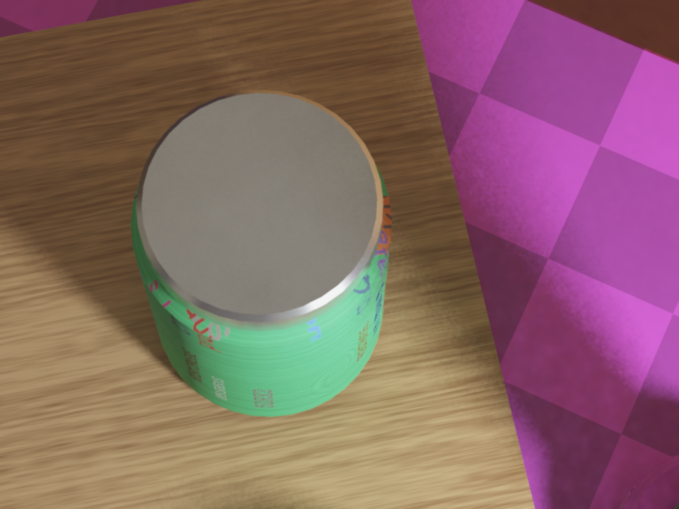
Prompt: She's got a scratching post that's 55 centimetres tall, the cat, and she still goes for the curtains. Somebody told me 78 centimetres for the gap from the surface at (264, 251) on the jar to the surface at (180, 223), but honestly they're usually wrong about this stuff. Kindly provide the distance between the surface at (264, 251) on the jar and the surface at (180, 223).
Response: 2.9 centimetres

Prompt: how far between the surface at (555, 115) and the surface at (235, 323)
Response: 21.2 centimetres

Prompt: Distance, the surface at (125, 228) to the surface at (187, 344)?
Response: 10.9 centimetres

